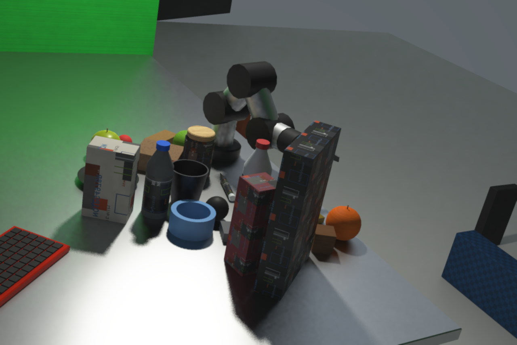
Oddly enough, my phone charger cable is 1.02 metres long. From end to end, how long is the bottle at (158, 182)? Roughly 0.18 metres
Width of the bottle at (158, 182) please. Roughly 0.06 metres
